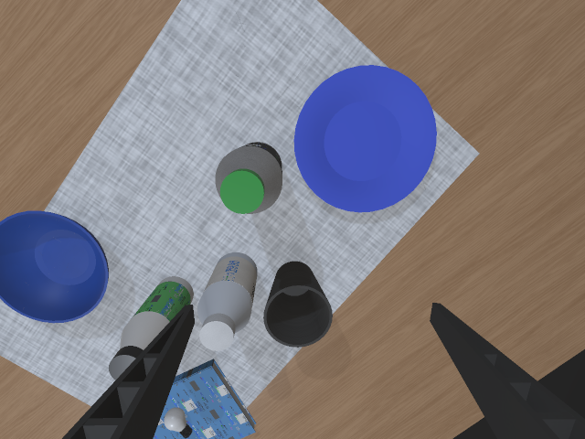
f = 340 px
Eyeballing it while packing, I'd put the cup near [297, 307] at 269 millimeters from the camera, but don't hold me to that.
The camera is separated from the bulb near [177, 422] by 443 millimeters.
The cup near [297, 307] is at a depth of 417 millimeters.
